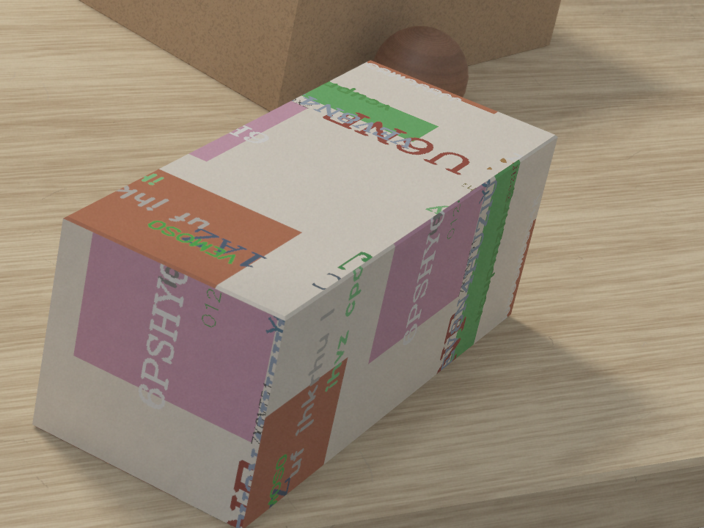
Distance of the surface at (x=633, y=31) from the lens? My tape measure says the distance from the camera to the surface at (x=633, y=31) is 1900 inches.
It looks closer to 40.9 inches, so I'd double-check that 1900 inches.
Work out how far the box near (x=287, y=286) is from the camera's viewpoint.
approx. 23.5 inches
